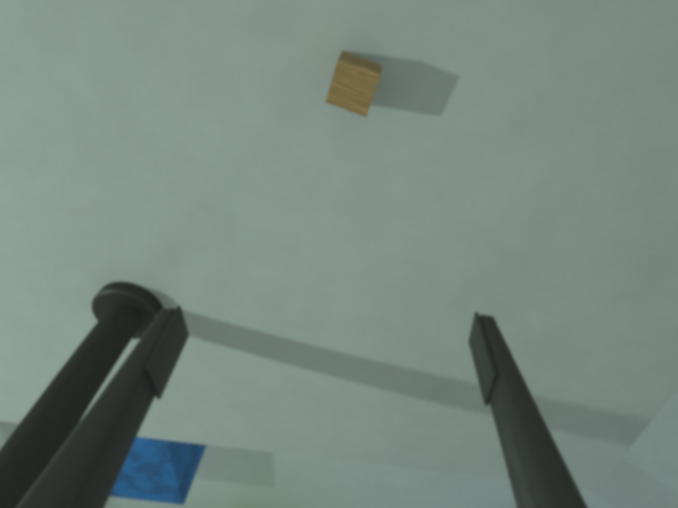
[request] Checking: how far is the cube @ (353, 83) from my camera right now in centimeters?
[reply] 38
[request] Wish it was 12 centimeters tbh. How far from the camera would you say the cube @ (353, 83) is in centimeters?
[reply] 38
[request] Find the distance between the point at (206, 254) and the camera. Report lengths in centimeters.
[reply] 55
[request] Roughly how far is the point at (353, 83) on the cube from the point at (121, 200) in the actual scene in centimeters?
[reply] 31
